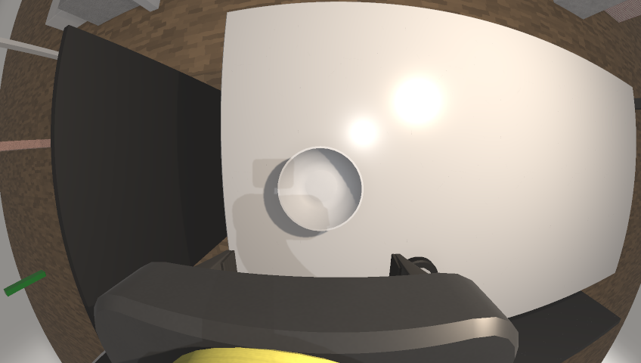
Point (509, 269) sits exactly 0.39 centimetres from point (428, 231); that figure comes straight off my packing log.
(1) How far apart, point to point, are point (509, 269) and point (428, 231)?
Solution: Roughly 25.7 centimetres. The 0.39 centimetres figure must have the wrong number or unit.
